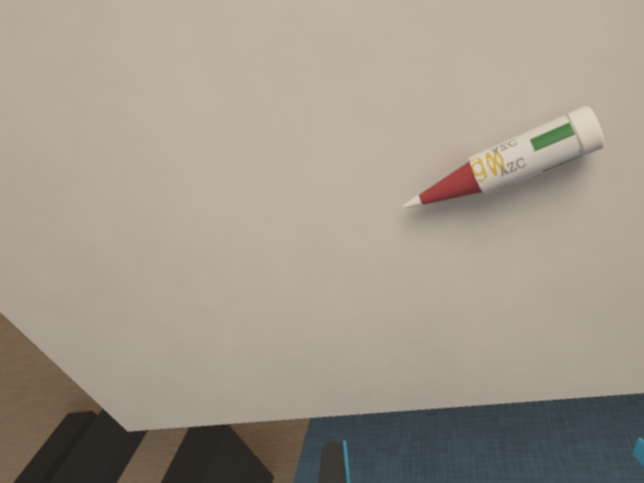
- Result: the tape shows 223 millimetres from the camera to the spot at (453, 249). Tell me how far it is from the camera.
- From what you told me, 223 millimetres.
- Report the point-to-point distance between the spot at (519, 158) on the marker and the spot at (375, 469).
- I get 600 millimetres.
